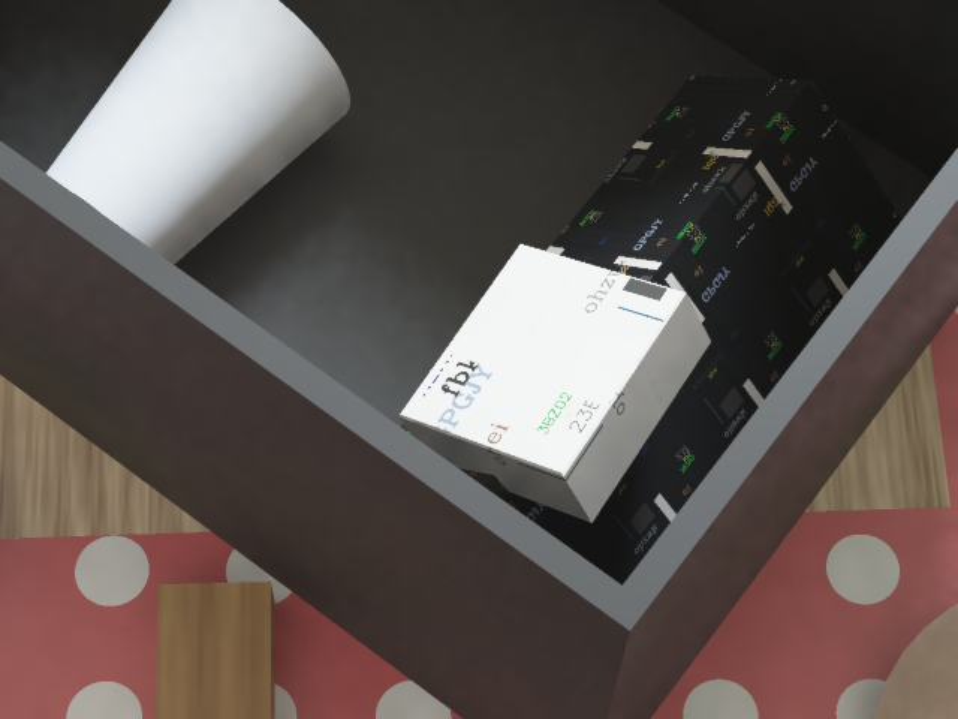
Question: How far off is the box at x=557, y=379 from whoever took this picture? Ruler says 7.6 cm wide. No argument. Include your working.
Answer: True span: about 7.6 cm (as stated)
Edges: (472, 314), (650, 433)
Span in pixels = sqrt((650 - 472)^2 + (433 - 314)^2) = 214 px
Focal length: about 2430 px
Depth = focal length * true span / span in pixels = 2430 * 7.6 / 214 = 86.3 cm
